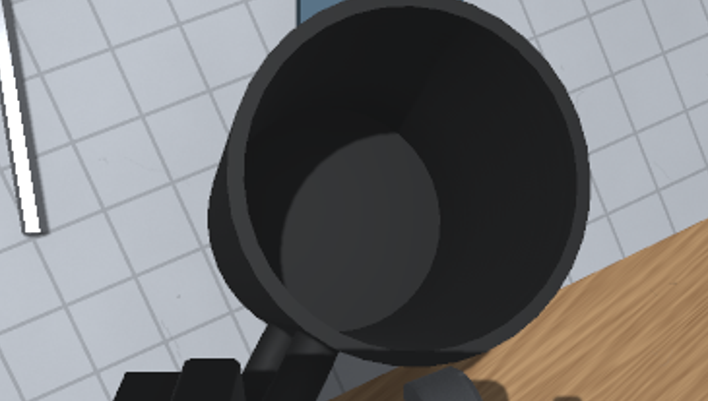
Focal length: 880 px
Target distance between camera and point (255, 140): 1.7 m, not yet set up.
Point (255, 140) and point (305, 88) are 0.036 m apart.
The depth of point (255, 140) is 0.257 m.
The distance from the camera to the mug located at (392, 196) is 0.264 m.
